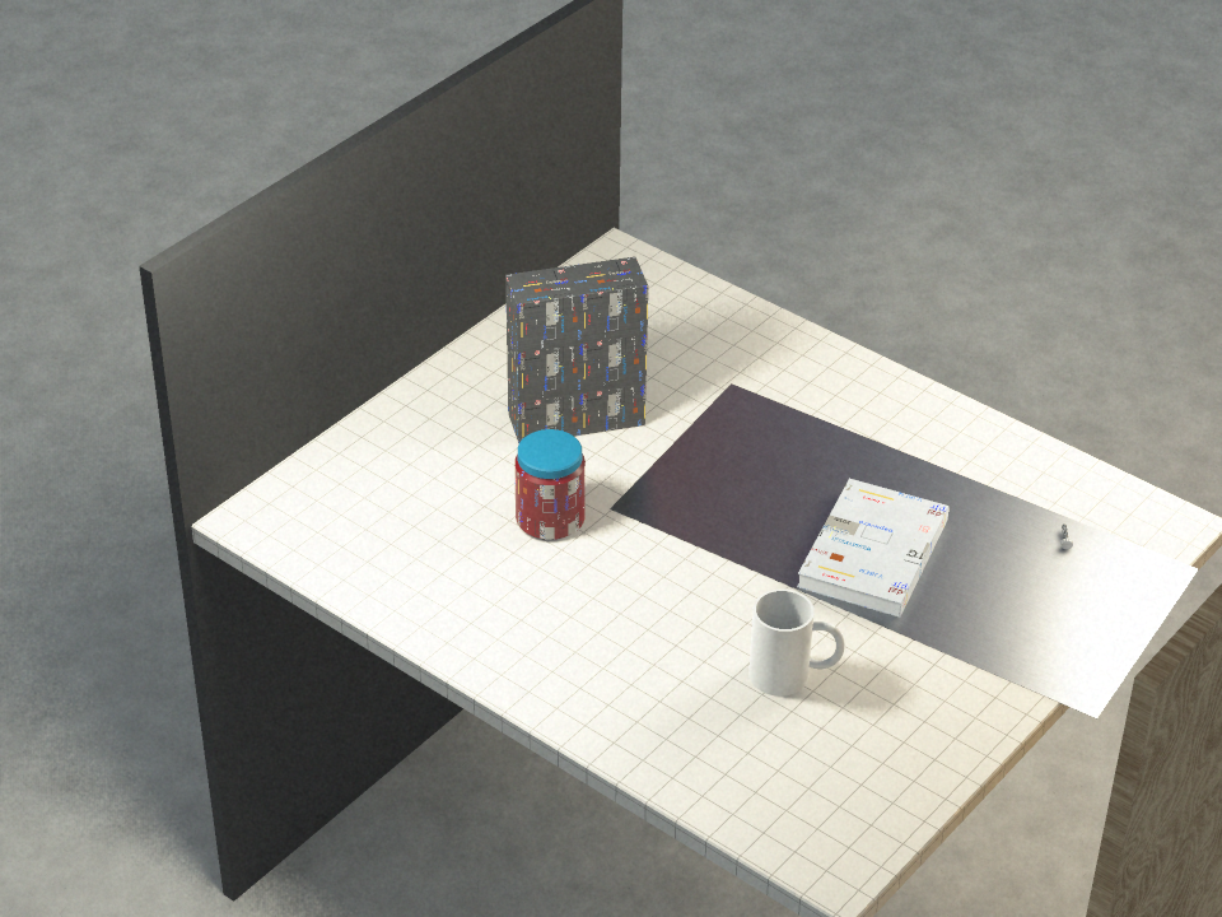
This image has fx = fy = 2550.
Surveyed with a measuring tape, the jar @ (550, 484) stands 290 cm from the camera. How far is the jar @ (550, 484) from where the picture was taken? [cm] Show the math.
Distance = 290.0 cm (from the question)
Answer: 290.0 cm
